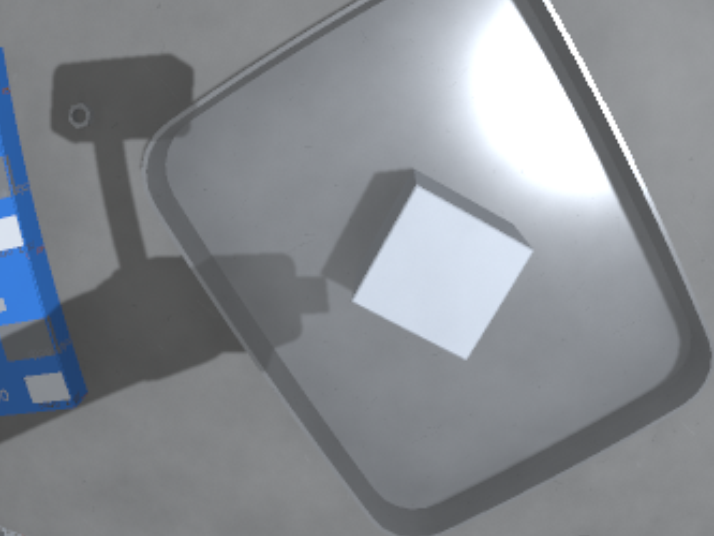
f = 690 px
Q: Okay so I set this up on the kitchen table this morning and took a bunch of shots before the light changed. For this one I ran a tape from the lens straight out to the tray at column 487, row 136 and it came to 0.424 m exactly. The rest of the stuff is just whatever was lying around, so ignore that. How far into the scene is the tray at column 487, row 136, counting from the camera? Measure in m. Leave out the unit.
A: 0.424
